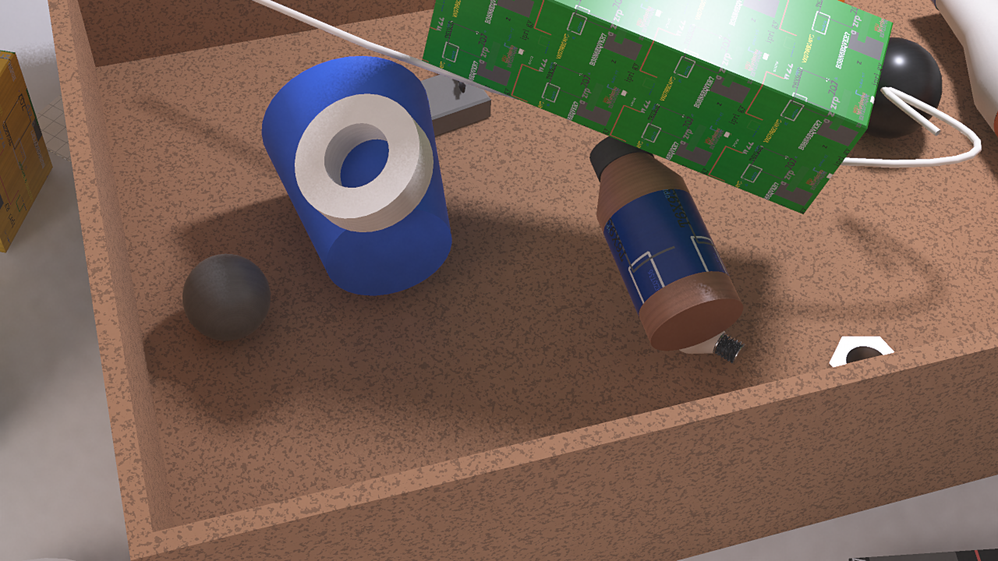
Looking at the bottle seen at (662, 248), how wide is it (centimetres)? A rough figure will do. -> The bottle seen at (662, 248) has a width of 5 cm.
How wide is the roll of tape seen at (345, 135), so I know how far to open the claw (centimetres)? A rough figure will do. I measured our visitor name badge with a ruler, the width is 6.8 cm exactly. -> The span of the roll of tape seen at (345, 135) from edge to edge is 6 cm.
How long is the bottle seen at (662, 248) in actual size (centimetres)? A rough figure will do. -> Along its longest axis, the bottle seen at (662, 248) measures 11 cm.
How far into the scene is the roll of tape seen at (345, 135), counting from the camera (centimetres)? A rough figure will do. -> The range from the camera to the roll of tape seen at (345, 135) is 64 cm.
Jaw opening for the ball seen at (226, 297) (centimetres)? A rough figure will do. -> The ball seen at (226, 297) has a width of 4 cm.
